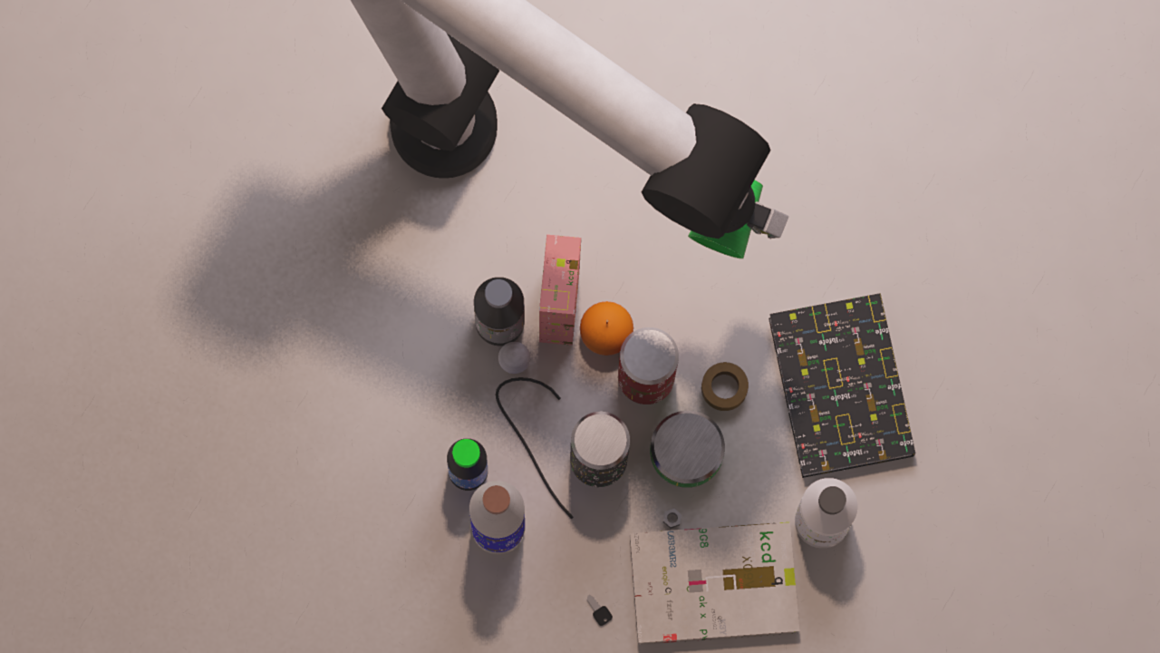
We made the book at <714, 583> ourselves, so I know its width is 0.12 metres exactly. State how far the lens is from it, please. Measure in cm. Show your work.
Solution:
Actual size = 12.0 cm, as given
Edges: (710, 528), (718, 638)
Size in the image = sqrt((718 - 710)^2 + (638 - 528)^2) = 110 px
Focal length: about 3400 px
Distance = focal length * actual size / size in the image = 3400 * 12.0 / 110 = 370.9 cm
